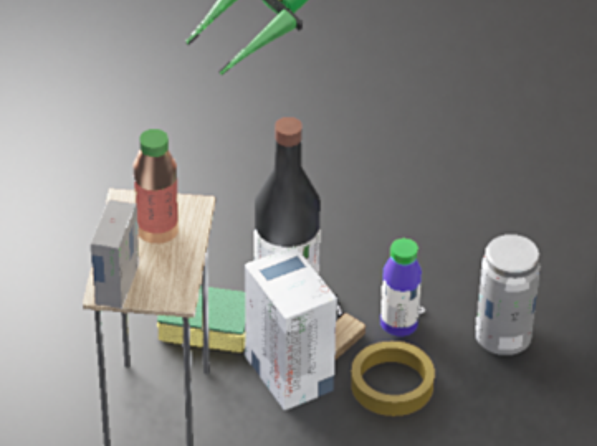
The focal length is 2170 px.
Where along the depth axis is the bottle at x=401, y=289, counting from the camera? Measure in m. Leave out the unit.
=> 2.54
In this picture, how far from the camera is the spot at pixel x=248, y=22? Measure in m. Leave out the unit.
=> 3.03
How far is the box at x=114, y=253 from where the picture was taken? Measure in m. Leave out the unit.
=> 2.19
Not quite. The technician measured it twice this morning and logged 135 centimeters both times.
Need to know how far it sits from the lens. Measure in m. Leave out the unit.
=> 1.35
